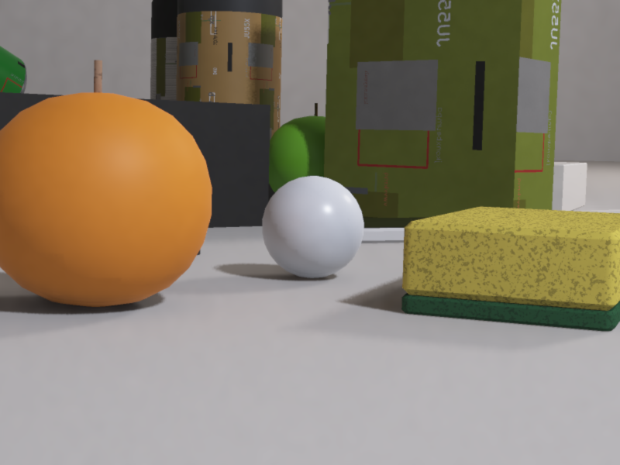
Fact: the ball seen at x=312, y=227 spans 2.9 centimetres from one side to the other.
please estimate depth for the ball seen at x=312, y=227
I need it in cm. 29.2
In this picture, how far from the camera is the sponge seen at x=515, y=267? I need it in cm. 23.6
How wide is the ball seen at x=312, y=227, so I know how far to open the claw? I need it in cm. 2.9
